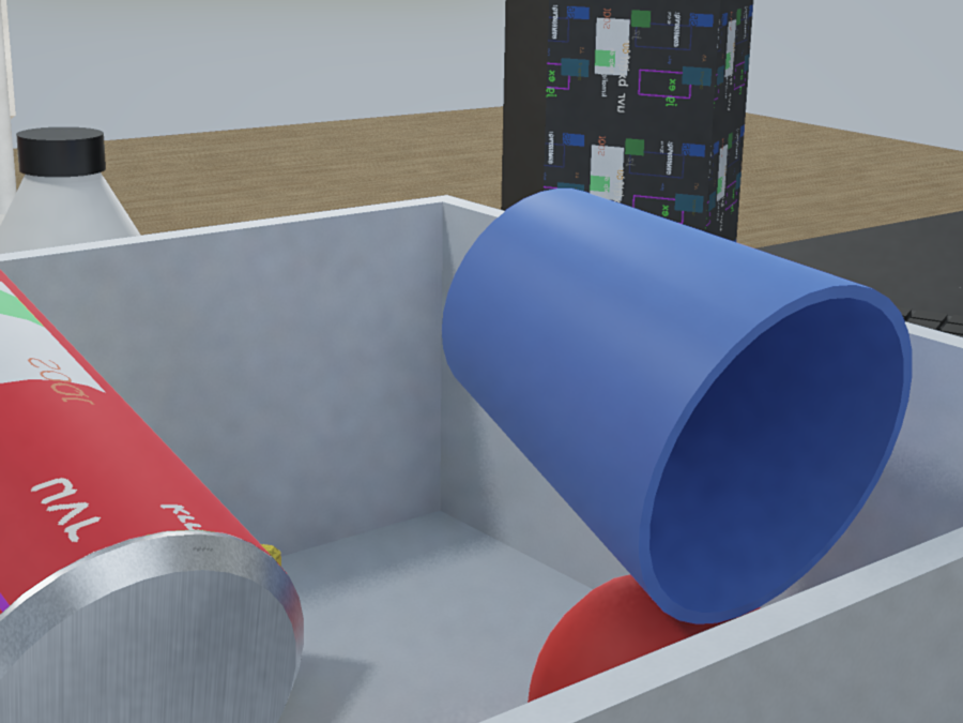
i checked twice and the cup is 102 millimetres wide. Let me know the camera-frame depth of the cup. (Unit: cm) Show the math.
Real span ≈ 10.2 cm (from the question)
Edges: (551, 485), (798, 264)
Apparent span = √((798 - 551)² + (485 - 264)²) = 331 px
Focal length ≈ 1550 px
Distance from the camera = focal length × real span / apparent span = 1550 × 10.2 / 331 = 47.8 cm
